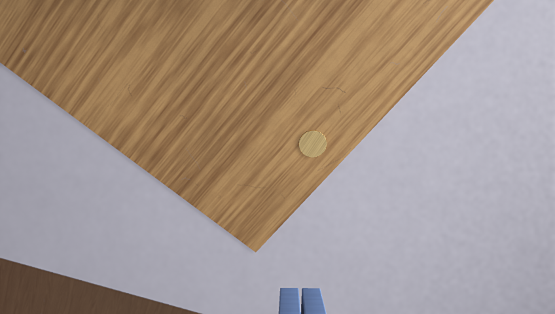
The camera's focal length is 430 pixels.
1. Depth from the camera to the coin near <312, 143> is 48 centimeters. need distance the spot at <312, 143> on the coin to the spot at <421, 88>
13.1 centimeters.
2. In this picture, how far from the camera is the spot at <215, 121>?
47.4 centimeters.
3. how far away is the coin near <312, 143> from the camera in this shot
48 centimeters.
